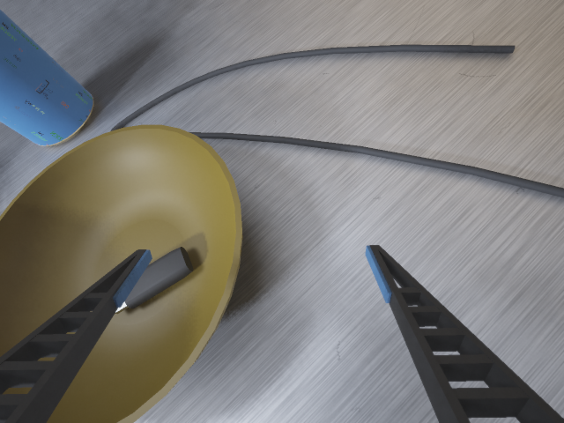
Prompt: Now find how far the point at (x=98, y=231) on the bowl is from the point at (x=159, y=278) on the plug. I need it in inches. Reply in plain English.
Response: A straight line from the point at (x=159, y=278) on the plug to the point at (x=98, y=231) on the bowl would be 2.8 inches long.

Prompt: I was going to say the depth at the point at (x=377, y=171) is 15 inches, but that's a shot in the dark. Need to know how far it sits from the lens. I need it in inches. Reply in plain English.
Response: The camera sees the point at (x=377, y=171) at a depth of 6.6 inches.

